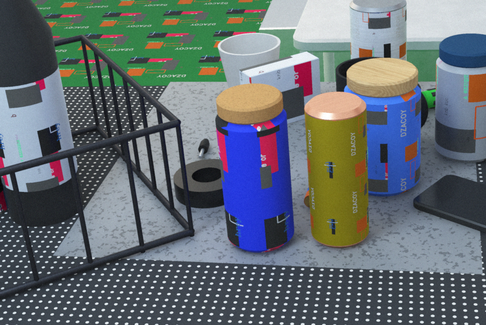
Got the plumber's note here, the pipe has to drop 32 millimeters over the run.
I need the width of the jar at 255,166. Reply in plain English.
It measures about 61 millimeters.

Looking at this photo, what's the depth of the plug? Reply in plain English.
The depth is 998 millimeters.

